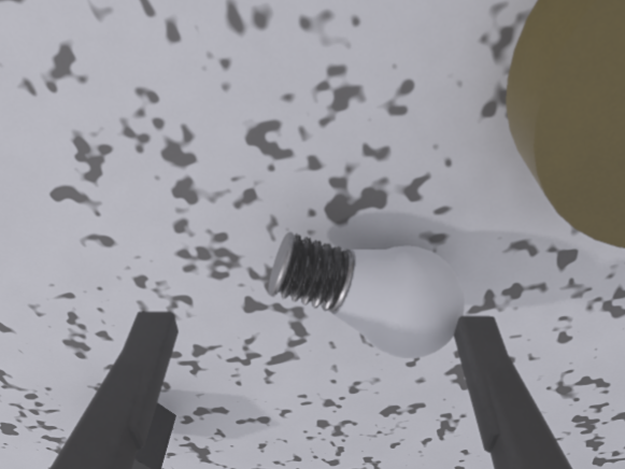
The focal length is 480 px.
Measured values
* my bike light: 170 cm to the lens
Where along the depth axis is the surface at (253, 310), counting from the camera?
15.1 cm.

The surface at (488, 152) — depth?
11.3 cm.

